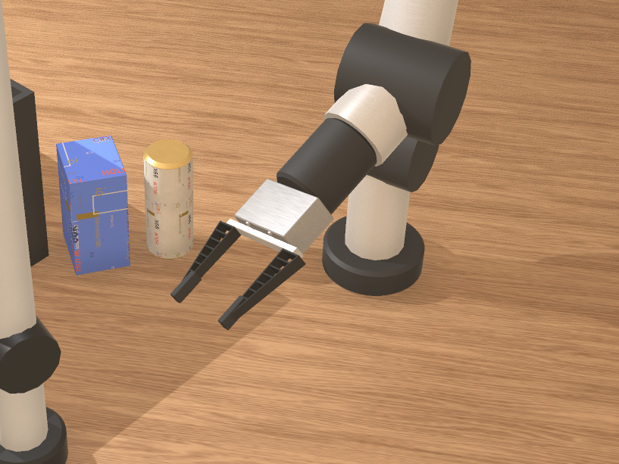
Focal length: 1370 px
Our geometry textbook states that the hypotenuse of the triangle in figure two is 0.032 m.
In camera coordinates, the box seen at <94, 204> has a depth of 1.46 m.
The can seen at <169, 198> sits 1.48 m from the camera.
